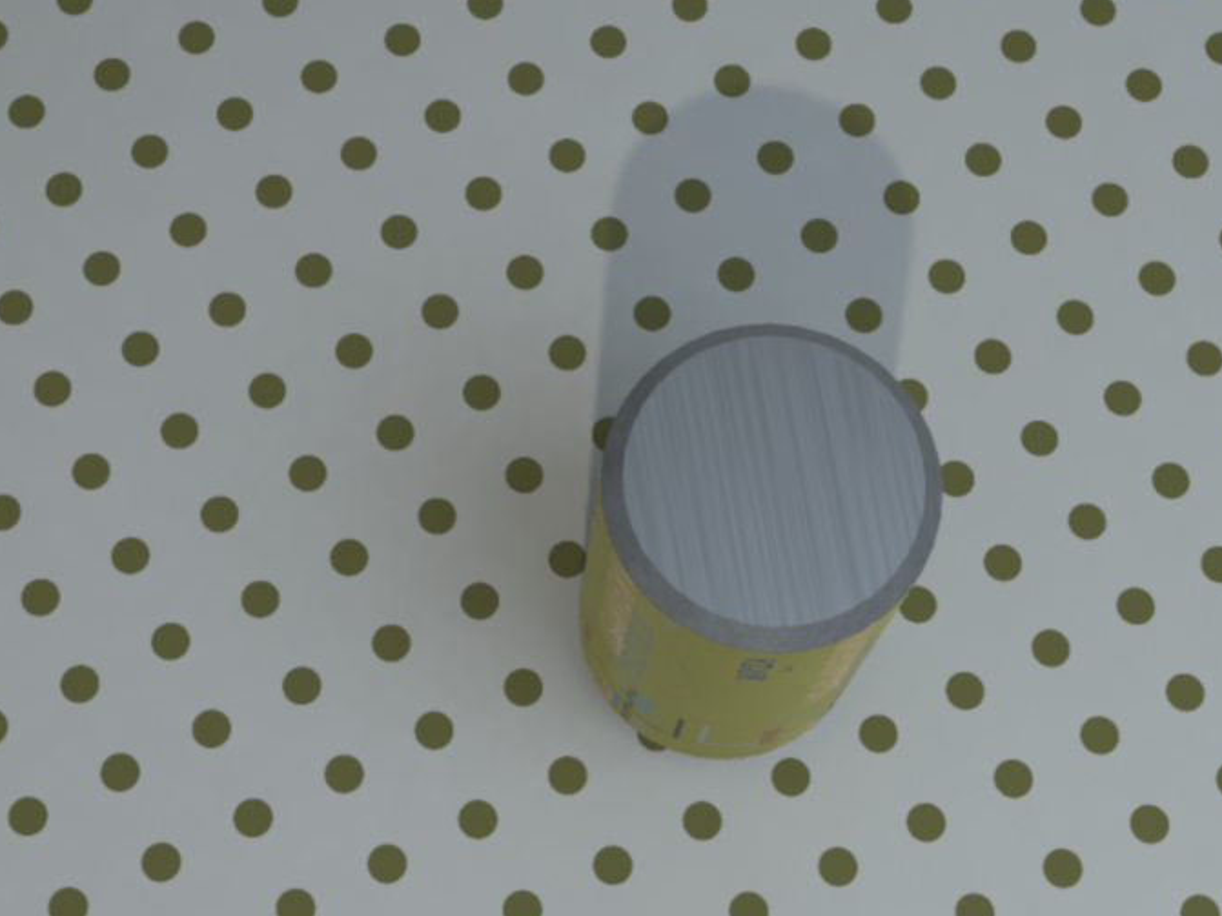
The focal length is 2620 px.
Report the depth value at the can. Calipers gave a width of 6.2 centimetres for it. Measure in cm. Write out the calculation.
Actual size: about 6.2 cm (your figure)
Endpoints: (605, 446), (883, 629)
Size in pixels = sqrt((883 - 605)^2 + (629 - 446)^2) = 333 px
Distance from the camera = focal length * actual size / size in pixels = 2620 * 6.2 / 333 = 48.8 cm
